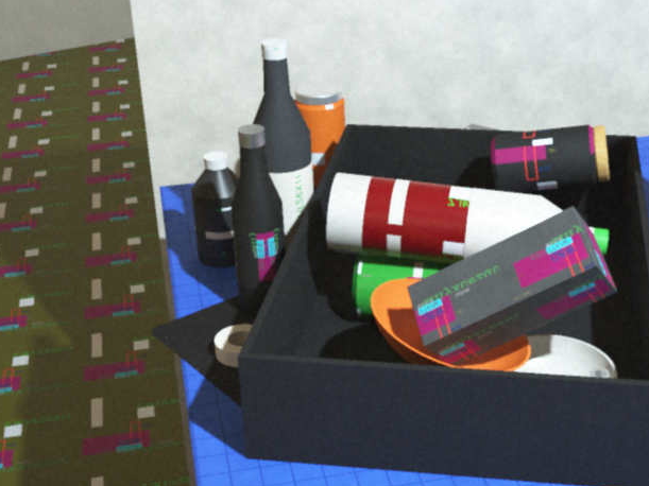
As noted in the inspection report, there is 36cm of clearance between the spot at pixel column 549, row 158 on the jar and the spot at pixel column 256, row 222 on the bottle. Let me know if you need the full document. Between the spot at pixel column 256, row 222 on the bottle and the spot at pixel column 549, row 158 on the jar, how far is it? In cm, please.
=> 36cm
